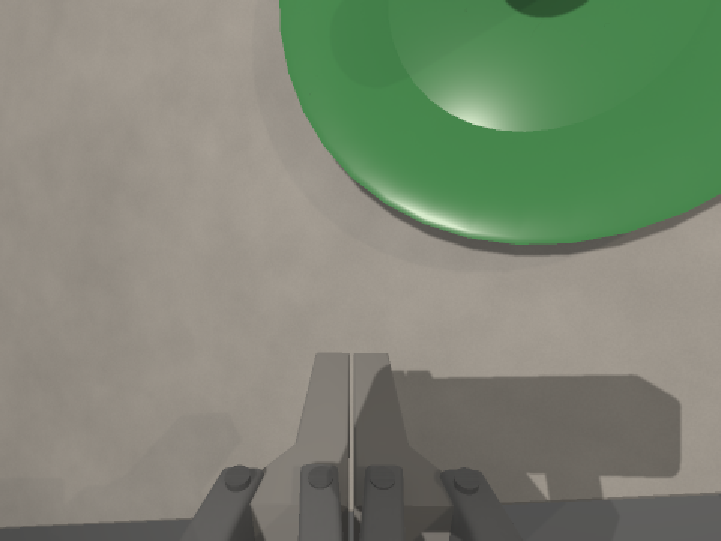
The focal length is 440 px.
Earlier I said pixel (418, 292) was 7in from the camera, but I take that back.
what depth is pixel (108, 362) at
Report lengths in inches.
9.3in

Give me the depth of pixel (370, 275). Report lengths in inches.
7.6in

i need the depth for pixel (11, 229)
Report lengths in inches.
9.8in

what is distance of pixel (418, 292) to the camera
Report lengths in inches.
7.4in

